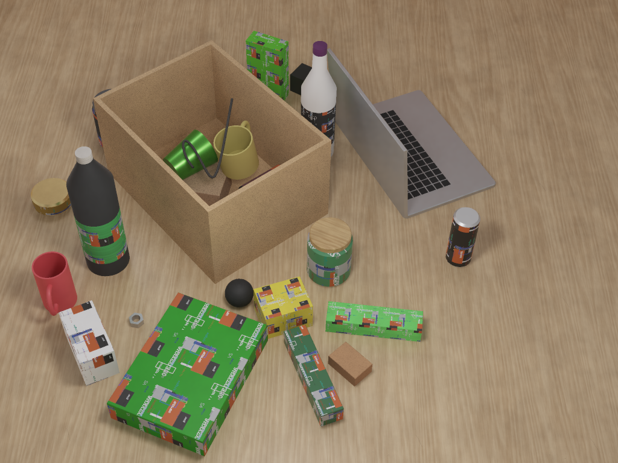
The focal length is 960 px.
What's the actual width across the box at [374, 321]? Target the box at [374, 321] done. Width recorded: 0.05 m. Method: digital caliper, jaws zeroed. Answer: The stated value is 0.05 m.
